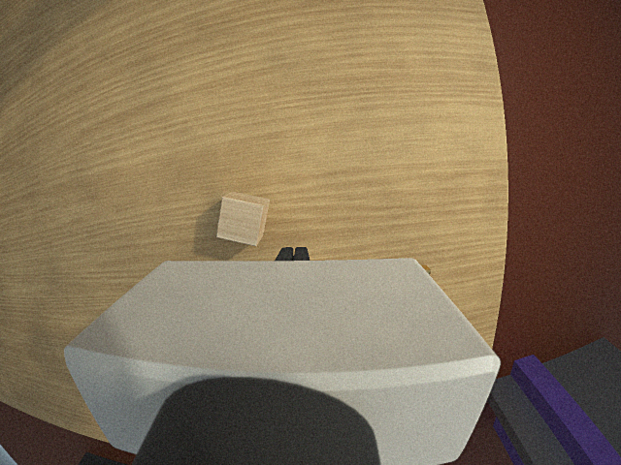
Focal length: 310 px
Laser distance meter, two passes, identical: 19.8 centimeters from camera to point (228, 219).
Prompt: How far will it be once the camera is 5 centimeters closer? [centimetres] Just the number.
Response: 14.8

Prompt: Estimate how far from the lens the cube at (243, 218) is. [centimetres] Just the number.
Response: 19.8

